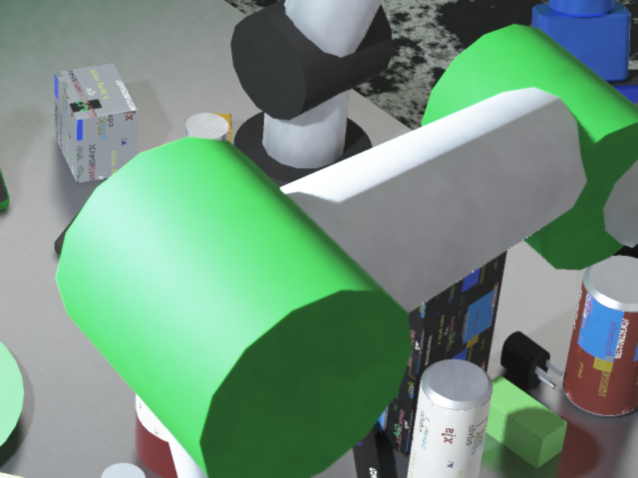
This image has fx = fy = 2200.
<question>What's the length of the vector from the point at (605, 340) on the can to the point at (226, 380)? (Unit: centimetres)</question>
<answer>90.1</answer>
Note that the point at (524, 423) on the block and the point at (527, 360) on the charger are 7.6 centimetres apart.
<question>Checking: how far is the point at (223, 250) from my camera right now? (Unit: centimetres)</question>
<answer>88.7</answer>
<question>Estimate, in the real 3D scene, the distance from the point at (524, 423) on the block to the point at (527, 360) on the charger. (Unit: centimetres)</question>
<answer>7.6</answer>
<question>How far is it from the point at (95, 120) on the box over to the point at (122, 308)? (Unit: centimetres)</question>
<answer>102.8</answer>
